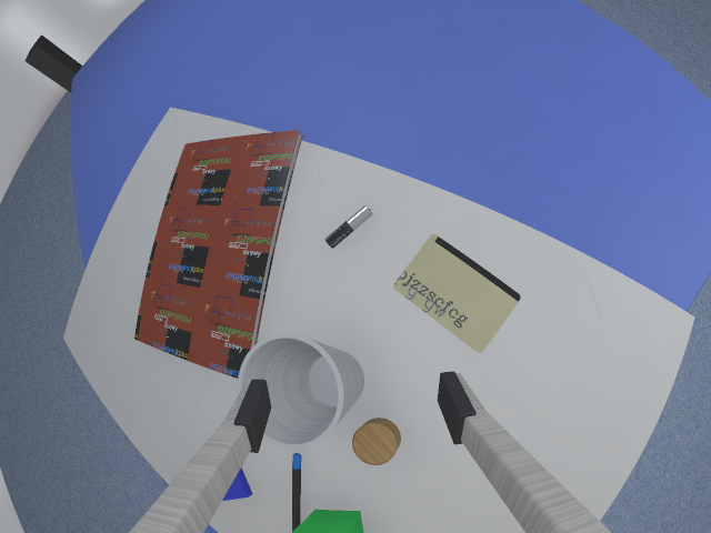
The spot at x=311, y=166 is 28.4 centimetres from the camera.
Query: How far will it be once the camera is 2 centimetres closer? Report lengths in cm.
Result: 26.4
